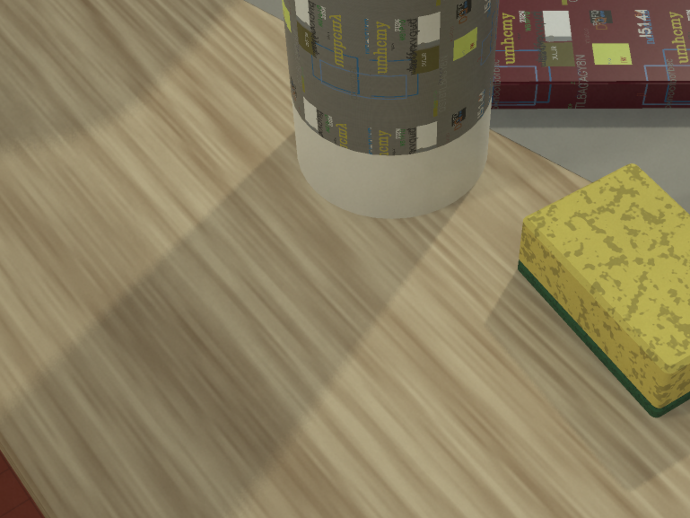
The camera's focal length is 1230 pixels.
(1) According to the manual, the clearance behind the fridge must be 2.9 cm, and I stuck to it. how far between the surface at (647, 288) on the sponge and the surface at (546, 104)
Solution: ~13.8 cm
